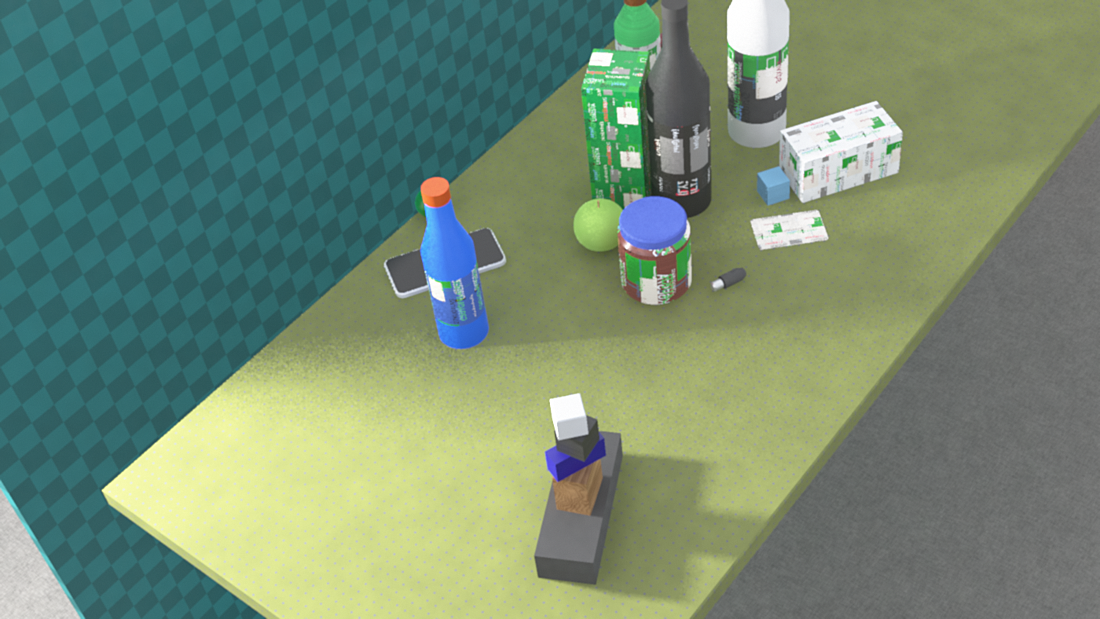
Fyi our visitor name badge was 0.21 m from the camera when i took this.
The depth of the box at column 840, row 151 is 1.81 m.
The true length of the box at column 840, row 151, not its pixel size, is 0.15 m.
